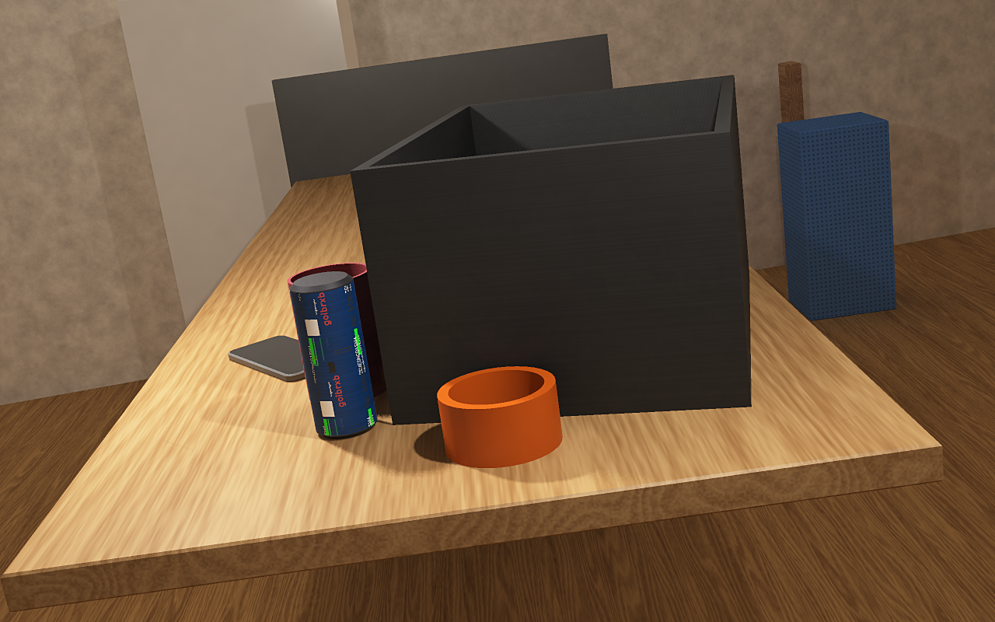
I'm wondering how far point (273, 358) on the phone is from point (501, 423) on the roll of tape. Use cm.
41.2 cm
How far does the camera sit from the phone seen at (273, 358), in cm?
121.9 cm
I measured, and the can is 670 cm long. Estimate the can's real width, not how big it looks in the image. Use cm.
5.2 cm
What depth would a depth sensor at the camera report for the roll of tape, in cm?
88.2 cm
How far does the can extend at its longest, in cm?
That 670 cm doesn't fit this picture. I'd estimate 13.9 cm.
